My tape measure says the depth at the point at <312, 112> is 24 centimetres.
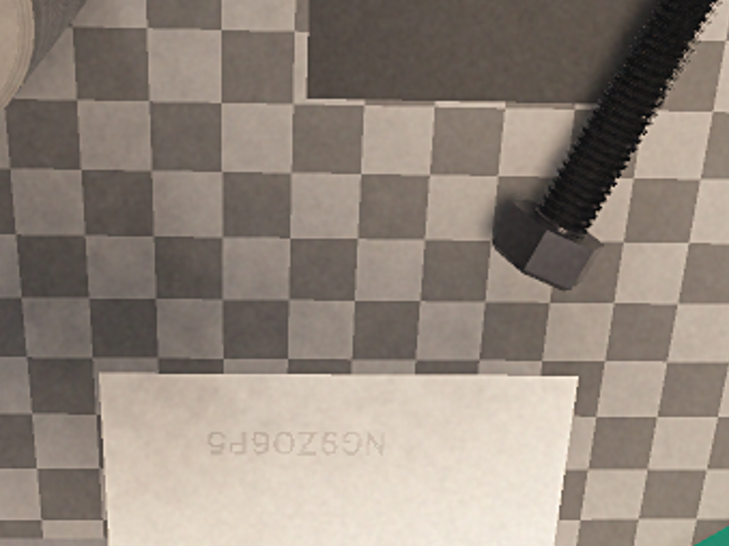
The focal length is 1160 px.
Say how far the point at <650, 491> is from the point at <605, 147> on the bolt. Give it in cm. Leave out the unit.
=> 9.5
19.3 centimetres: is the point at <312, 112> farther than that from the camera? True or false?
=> true
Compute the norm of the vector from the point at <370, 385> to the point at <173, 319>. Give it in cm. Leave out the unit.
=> 4.8
